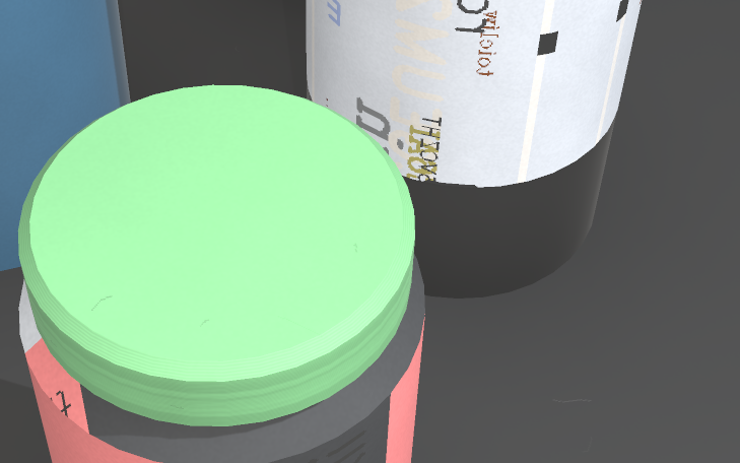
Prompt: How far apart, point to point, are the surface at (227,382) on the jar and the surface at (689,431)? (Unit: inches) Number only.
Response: 6.6

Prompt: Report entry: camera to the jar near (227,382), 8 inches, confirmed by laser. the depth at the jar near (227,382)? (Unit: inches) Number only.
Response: 8

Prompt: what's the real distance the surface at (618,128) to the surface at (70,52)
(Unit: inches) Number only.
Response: 6.1

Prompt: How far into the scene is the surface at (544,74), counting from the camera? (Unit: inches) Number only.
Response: 12.3

